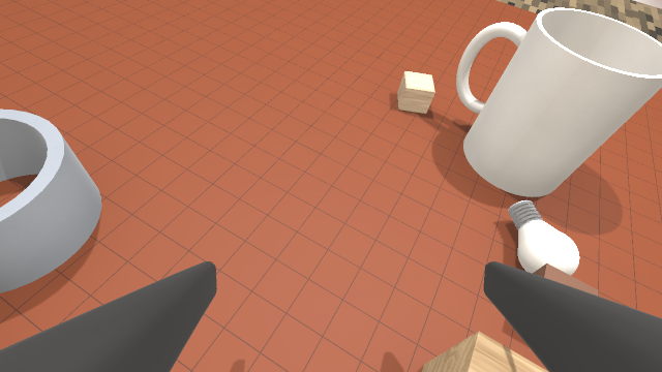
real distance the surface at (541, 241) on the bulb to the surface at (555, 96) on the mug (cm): 9
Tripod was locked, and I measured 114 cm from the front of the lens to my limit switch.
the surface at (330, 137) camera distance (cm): 28
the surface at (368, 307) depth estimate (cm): 19
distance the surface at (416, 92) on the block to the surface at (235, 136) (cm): 16
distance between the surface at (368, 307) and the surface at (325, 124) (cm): 16
